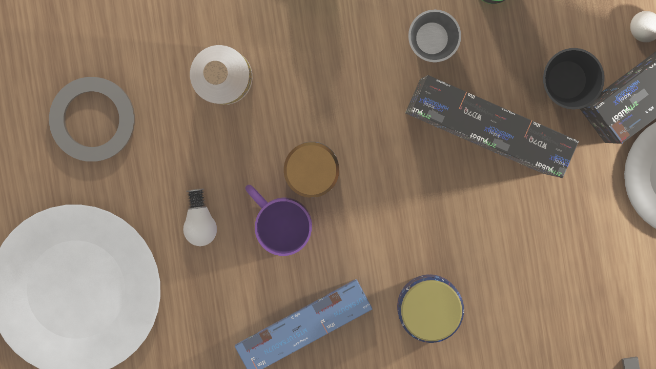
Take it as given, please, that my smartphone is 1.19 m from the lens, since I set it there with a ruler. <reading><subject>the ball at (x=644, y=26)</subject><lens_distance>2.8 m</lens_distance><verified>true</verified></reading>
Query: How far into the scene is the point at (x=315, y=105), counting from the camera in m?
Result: 2.83 m.
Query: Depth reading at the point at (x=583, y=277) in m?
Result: 2.84 m.
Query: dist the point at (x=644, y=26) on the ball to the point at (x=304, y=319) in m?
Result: 0.47 m.
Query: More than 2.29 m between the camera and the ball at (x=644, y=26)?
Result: Yes.
